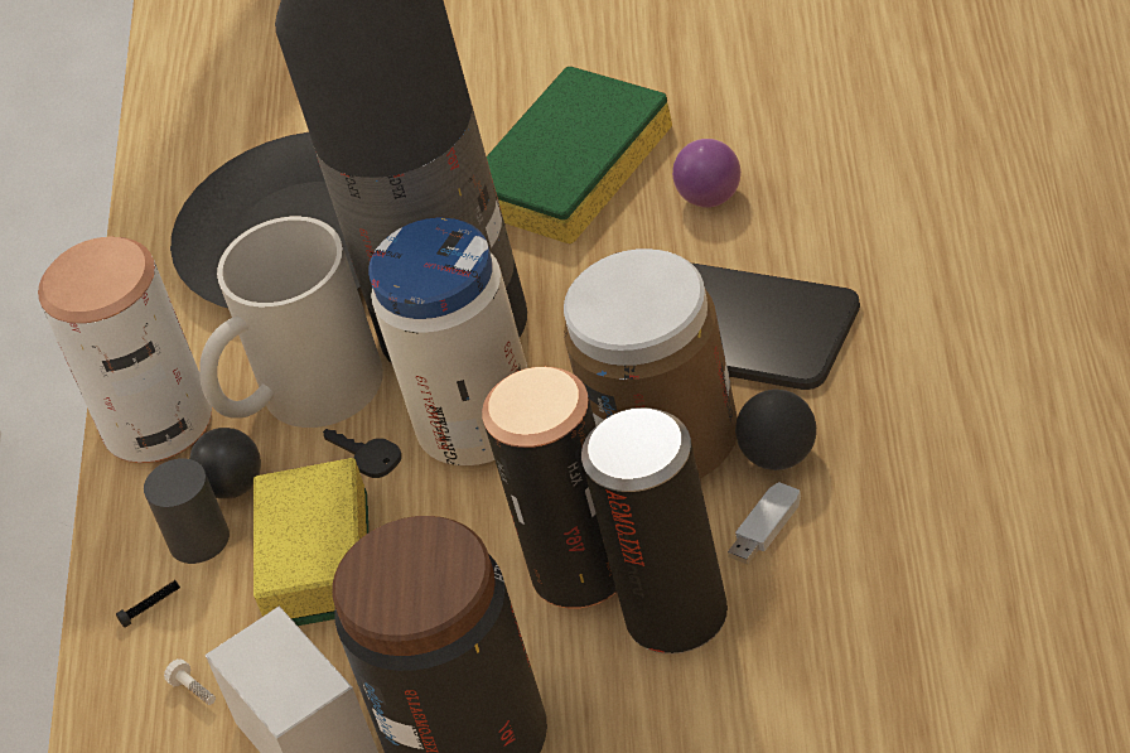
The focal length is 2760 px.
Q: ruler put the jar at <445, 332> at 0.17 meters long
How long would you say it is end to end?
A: 0.17 meters
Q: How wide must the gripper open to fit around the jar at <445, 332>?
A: 0.08 meters
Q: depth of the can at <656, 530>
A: 1.61 meters
